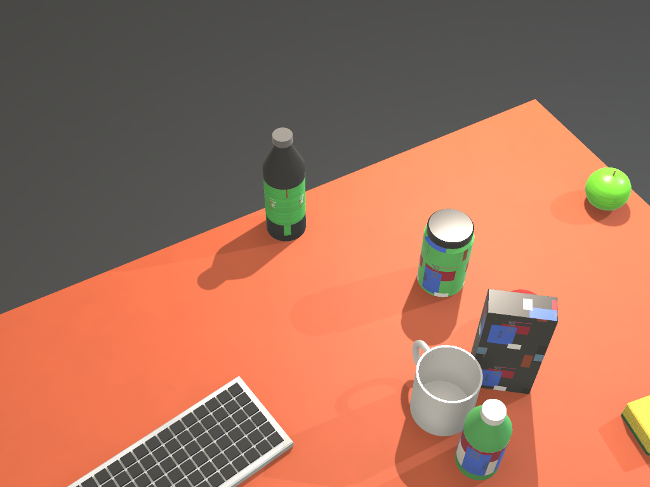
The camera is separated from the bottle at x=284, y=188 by 127 centimetres.
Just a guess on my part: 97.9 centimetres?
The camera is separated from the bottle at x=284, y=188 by 127 centimetres.
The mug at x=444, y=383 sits 119.9 centimetres from the camera.
